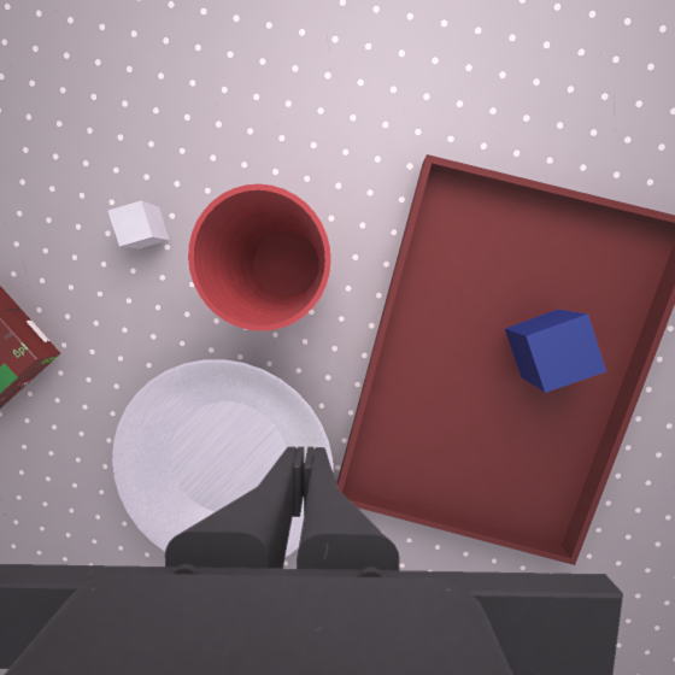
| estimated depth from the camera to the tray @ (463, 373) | 28.9 centimeters |
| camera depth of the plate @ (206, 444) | 30.8 centimeters |
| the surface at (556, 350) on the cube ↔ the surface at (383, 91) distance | 20.1 centimeters |
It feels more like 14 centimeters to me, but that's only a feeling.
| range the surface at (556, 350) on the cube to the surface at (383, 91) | 20.1 centimeters |
